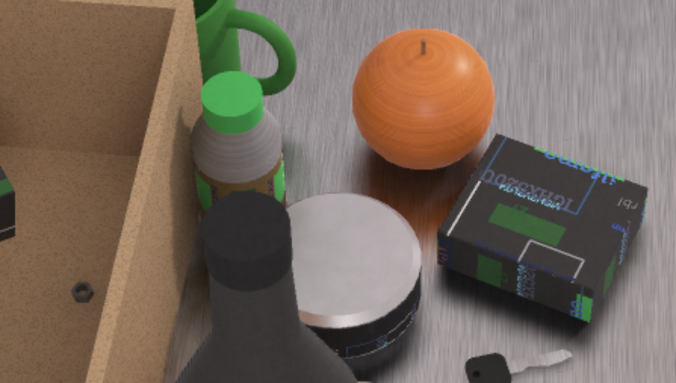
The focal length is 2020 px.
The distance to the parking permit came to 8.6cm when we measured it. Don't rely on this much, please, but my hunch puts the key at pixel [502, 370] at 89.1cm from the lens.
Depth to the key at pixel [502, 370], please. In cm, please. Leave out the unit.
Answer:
99.8
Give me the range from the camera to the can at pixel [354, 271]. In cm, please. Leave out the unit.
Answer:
99.9
